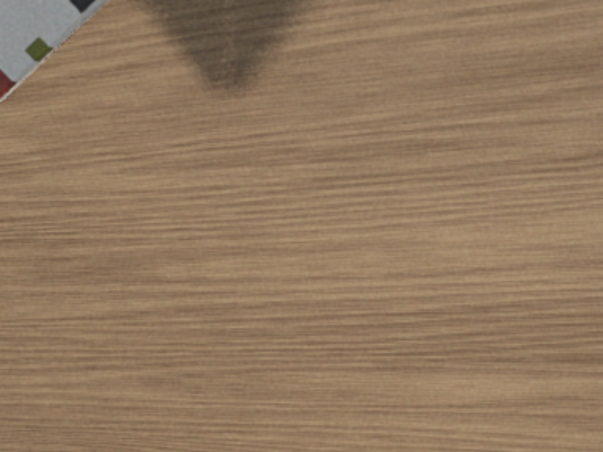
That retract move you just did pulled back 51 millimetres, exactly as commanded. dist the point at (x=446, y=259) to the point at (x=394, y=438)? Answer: 79 millimetres
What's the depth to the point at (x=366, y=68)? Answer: 169 millimetres
